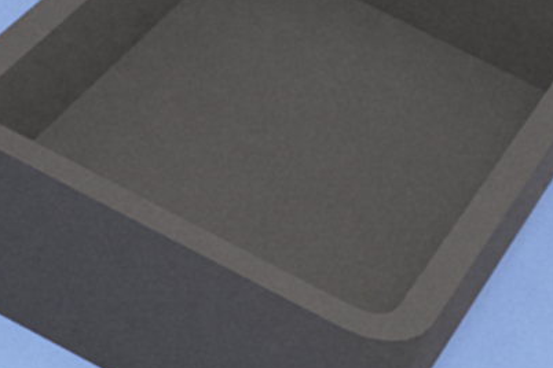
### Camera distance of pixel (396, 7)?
627 mm

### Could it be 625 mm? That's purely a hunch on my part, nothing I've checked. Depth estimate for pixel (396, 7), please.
627 mm

